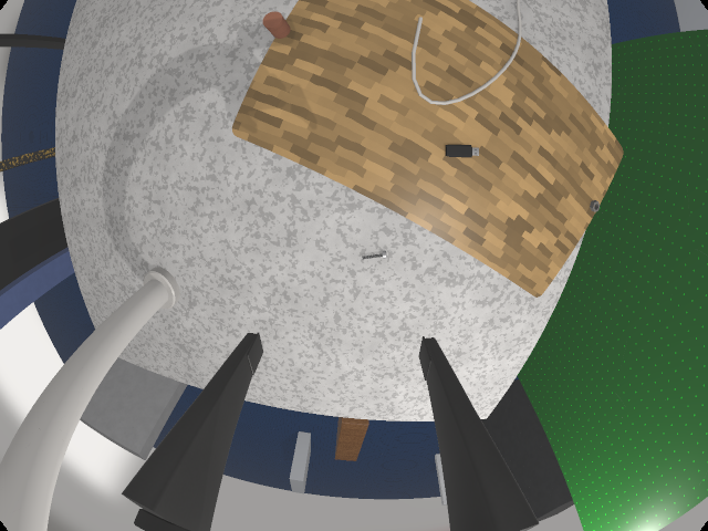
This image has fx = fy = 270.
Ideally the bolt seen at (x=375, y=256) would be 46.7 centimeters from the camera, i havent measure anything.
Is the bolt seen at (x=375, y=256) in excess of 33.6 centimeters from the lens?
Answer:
Yes.
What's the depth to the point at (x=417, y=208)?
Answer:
39.2 centimeters.
